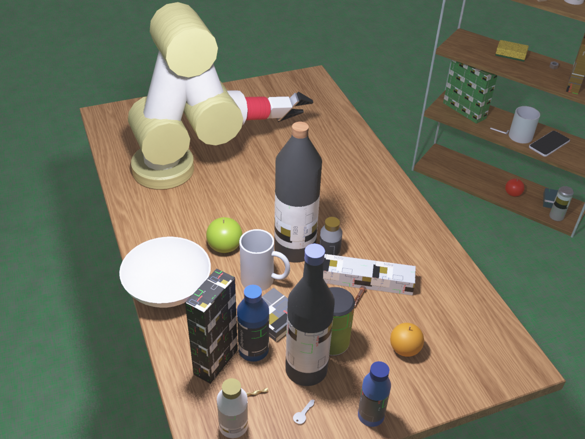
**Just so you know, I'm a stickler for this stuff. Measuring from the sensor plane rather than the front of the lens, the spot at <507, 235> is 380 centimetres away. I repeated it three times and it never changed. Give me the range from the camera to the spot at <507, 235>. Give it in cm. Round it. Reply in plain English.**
Depth: 380 centimetres.

